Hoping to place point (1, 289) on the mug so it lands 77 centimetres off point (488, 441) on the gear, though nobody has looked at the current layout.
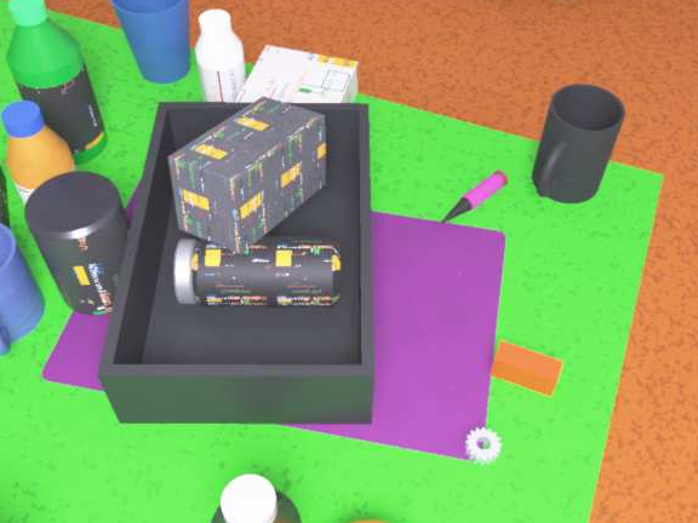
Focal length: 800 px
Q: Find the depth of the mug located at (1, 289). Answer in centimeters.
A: 63.7
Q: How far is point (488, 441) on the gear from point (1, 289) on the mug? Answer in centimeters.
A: 40.2
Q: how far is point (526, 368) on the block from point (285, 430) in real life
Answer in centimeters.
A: 19.9
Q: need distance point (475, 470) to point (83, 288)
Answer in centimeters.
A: 35
